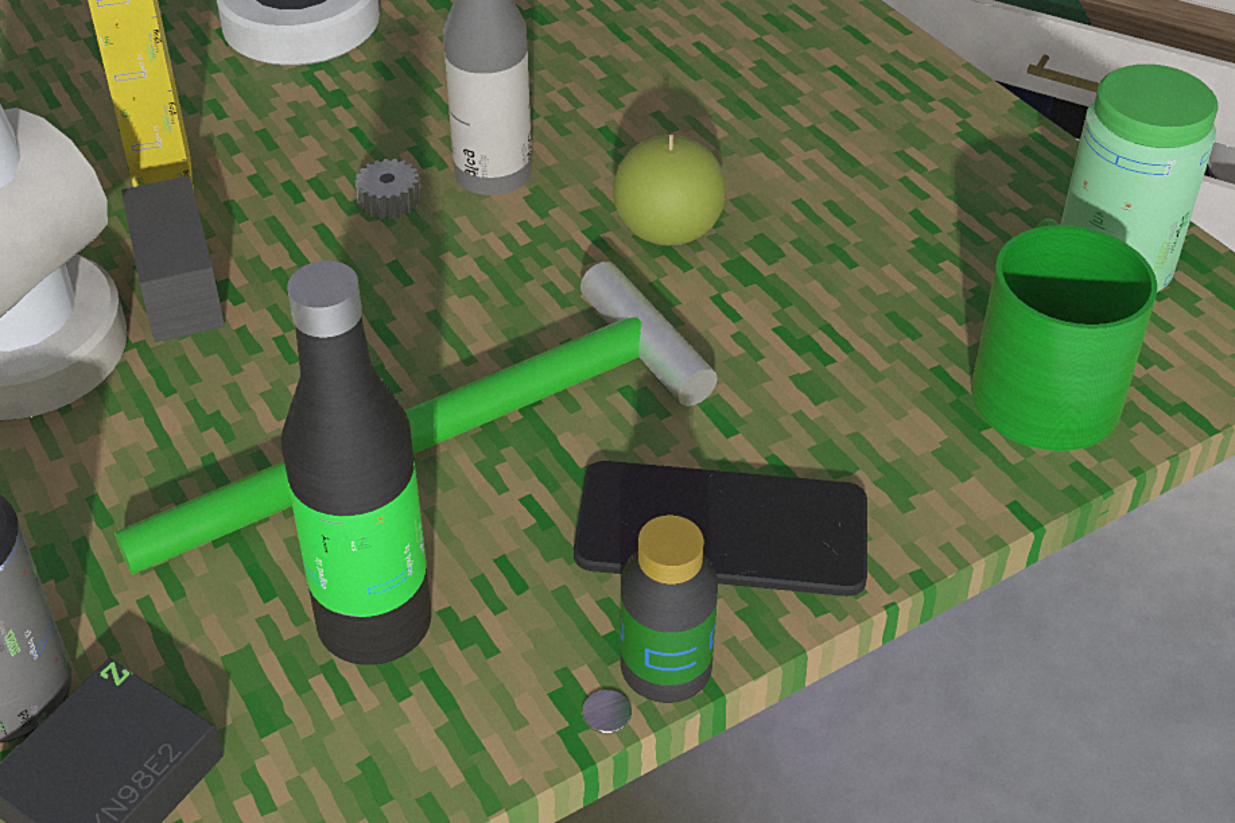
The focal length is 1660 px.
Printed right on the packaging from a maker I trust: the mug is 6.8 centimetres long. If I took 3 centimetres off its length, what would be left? It works out to 3.8 centimetres.
